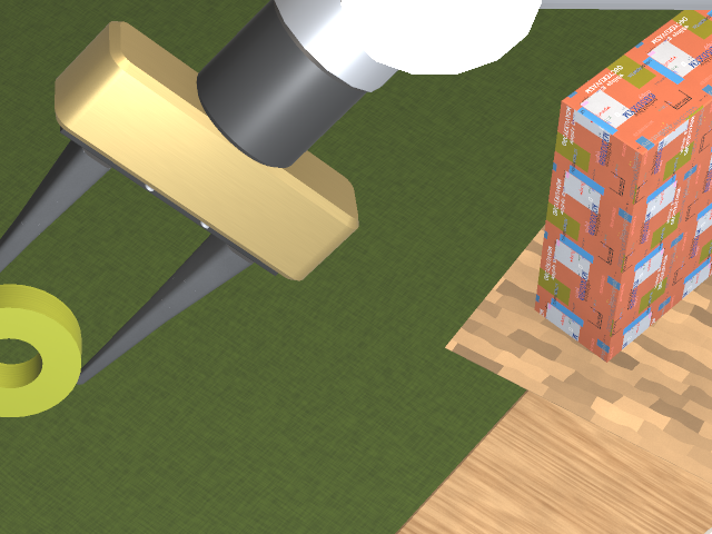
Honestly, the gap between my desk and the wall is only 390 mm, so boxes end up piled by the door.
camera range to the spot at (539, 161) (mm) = 2505
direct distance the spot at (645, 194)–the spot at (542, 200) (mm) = 1118
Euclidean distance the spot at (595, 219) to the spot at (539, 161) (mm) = 1129
